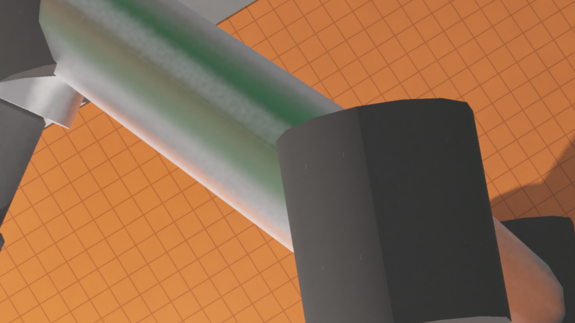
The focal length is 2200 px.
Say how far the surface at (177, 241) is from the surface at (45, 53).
14.9 inches

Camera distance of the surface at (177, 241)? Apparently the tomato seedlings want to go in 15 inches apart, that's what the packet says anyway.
64.2 inches

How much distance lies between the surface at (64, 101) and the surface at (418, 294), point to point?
13.5 inches

